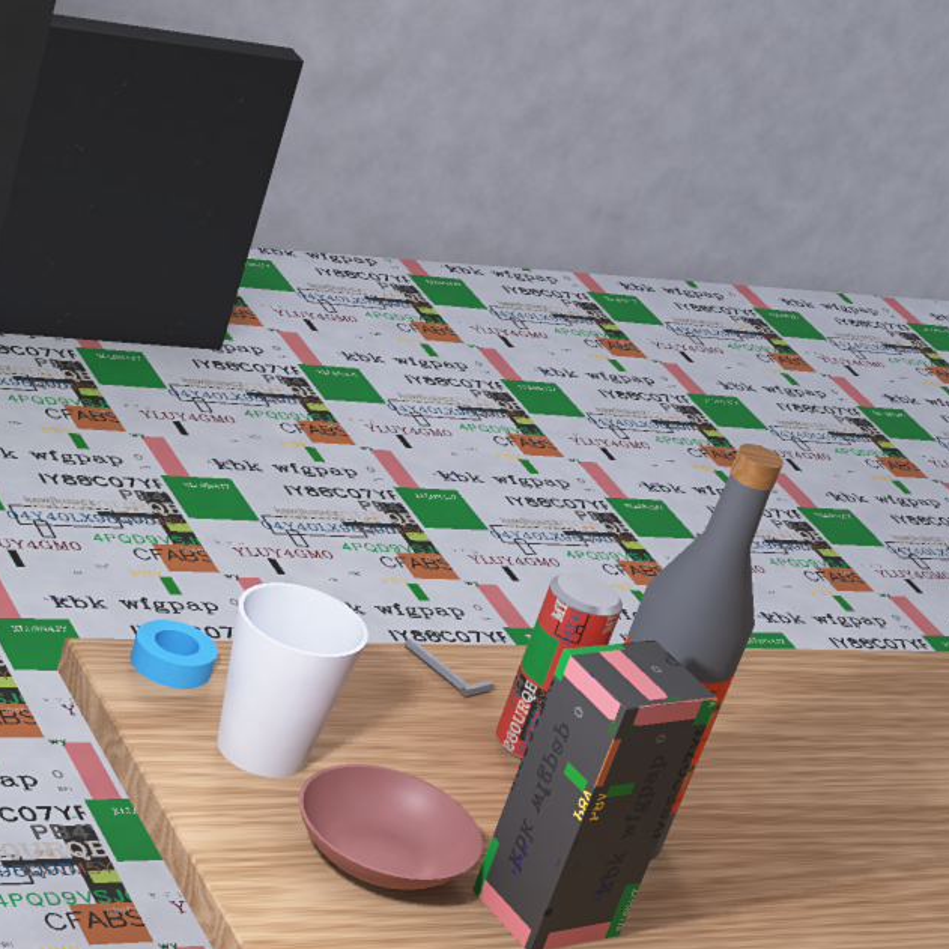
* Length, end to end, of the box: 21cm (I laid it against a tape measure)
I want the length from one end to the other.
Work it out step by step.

Physical size ~ 21.0 cm (as stated)
No estimate is needed, so the answer is 21.0 cm.
